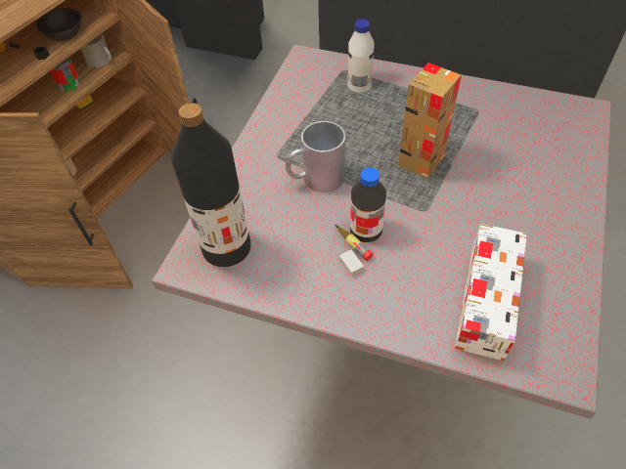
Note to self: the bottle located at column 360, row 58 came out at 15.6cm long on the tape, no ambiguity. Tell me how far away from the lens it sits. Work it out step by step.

True size ≈ 15.6 cm (as stated)
Edge pixels: (361, 20), (361, 92)
Size in pixels = 92 - 20 = 72 px
Focal length ≈ 560 px
Distance from the camera = focal length * true size / size in pixels = 560 * 15.6 / 72 = 121.3 cm
